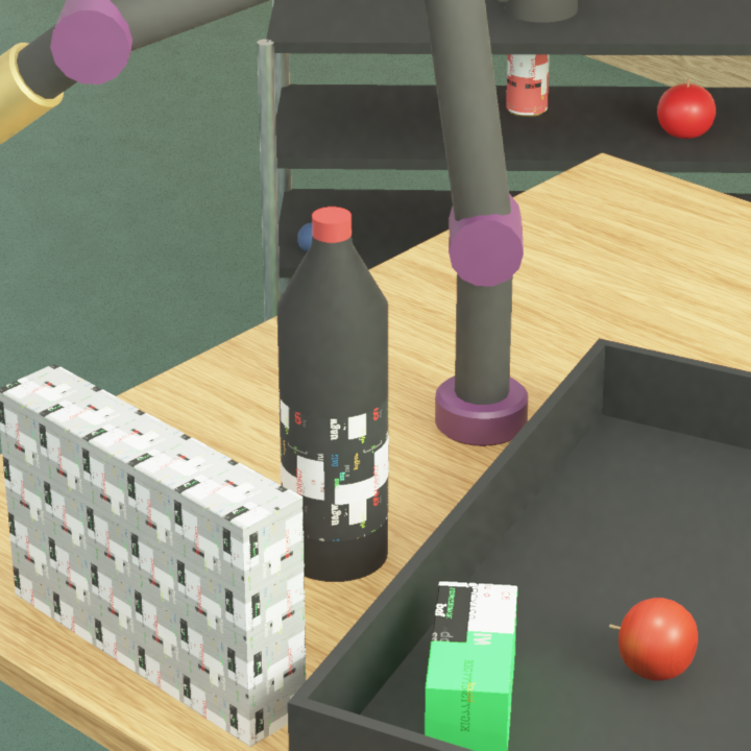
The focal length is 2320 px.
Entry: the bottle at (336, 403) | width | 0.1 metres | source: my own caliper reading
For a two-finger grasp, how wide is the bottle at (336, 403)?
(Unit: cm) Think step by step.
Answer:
True span: about 10.0 cm (given)
No estimate is needed, so the answer is 10.0 cm.
